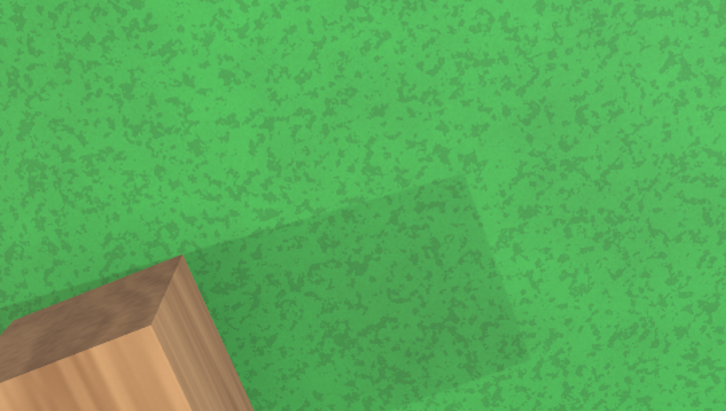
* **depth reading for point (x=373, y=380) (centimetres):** 23.8
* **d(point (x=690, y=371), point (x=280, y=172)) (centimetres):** 12.8
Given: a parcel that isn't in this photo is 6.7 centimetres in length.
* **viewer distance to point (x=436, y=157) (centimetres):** 22.5
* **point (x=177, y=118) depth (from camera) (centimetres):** 21.7
